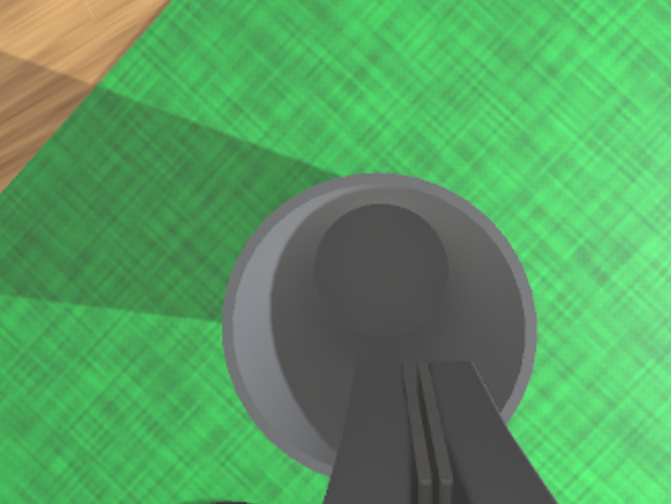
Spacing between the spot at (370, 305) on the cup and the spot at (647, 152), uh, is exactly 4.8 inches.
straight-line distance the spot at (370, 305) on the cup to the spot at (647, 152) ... 4.8 inches
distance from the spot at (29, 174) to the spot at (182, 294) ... 3.1 inches
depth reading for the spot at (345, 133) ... 10.5 inches
